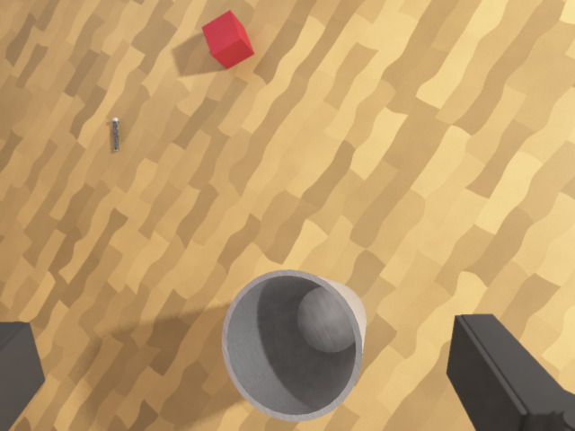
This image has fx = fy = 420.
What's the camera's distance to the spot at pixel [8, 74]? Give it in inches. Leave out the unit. 16.2
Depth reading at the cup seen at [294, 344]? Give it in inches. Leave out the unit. 10.8
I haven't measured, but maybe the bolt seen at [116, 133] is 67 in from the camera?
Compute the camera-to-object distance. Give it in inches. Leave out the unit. 14
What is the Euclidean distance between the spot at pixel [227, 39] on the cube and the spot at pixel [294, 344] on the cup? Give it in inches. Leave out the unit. 8.6
